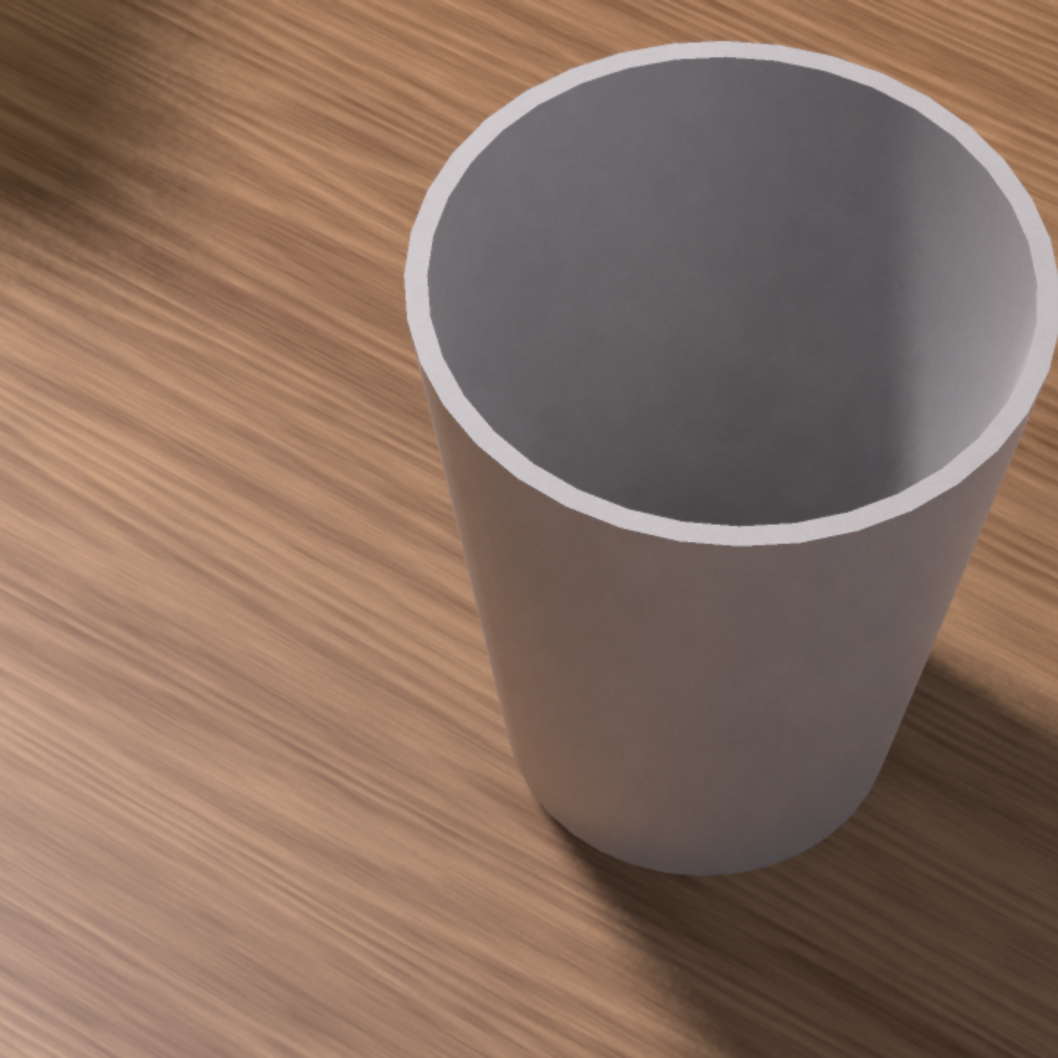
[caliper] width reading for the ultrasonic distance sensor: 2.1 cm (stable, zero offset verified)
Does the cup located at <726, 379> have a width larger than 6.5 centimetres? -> Yes
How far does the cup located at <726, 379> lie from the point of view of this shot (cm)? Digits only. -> 51
